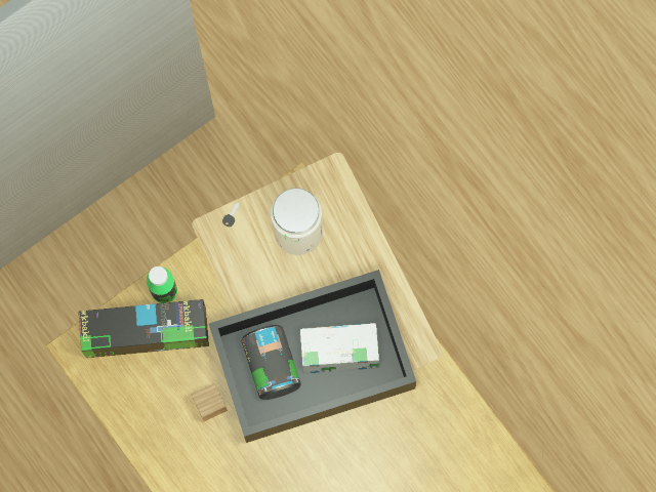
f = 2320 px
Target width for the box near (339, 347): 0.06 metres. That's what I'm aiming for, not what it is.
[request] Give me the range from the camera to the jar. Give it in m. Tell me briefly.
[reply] I'd estimate 3.83 metres.
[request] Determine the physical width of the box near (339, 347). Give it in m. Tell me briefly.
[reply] The box near (339, 347): about 0.08 metres.
